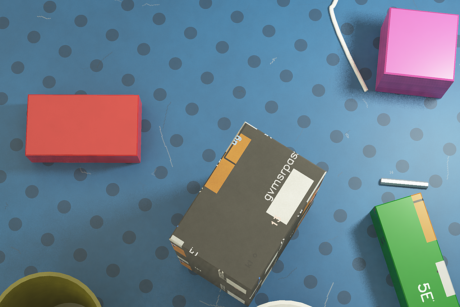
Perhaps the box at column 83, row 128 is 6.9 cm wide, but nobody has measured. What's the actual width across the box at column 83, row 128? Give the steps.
Distance from the camera ≈ 87.6 cm
Opposite edges: (83, 94), (83, 162)
Size in pixels = 162 − 94 = 68 px
Focal length ≈ 1060 px
True size = distance from the camera × size in pixels / focal length = 87.6 × 68 / 1060 = 5.6 cm
